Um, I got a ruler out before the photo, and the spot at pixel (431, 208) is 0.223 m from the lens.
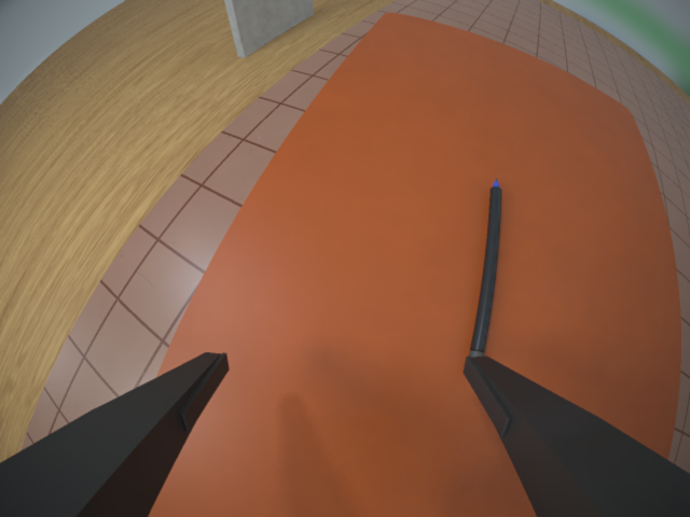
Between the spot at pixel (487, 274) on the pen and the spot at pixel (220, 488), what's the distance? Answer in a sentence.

Going straight from the spot at pixel (487, 274) on the pen to the spot at pixel (220, 488) covers 0.222 m.

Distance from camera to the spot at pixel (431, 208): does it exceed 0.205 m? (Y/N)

Y.

